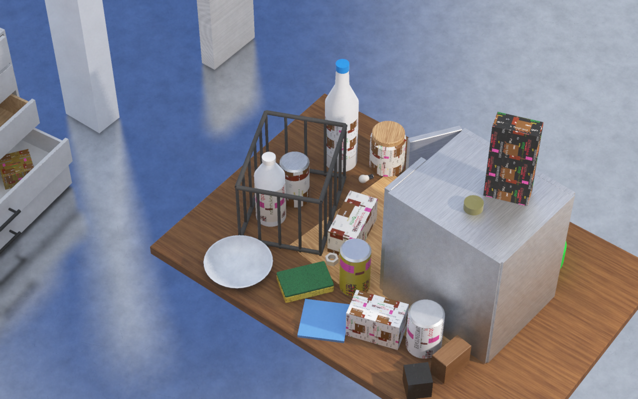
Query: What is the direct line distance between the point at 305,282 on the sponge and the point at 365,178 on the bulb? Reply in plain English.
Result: As the crow flies, the point at 305,282 on the sponge to the point at 365,178 on the bulb is 0.35 m.
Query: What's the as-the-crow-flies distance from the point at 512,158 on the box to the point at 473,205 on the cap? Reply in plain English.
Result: Straight-line distance, the point at 512,158 on the box to the point at 473,205 on the cap: 0.13 m.
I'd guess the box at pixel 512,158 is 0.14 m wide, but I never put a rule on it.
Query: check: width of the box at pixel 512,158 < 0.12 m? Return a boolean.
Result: true
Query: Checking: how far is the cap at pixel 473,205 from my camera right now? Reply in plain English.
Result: The camera sees the cap at pixel 473,205 at a depth of 2.61 m.
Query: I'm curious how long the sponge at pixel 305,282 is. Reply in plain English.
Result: The true length of the sponge at pixel 305,282, not its pixel size, is 0.11 m.
